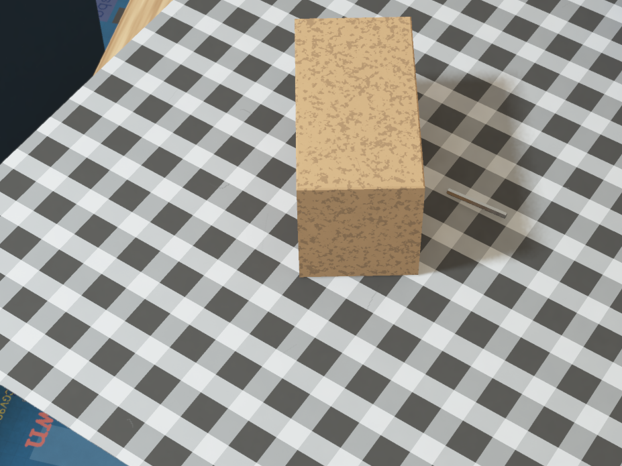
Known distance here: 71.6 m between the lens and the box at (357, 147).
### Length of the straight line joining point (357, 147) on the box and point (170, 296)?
13 centimeters

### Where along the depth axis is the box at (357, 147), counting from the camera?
I think there's been a mix-up: it looks like 71.6 centimeters, not 71.6 m.

